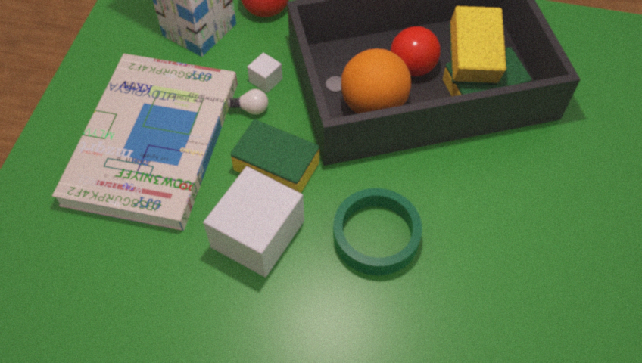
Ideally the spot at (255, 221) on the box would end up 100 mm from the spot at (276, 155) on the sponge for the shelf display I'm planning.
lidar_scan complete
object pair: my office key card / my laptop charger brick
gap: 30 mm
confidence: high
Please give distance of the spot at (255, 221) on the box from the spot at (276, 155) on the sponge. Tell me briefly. Straight line: 102 mm.
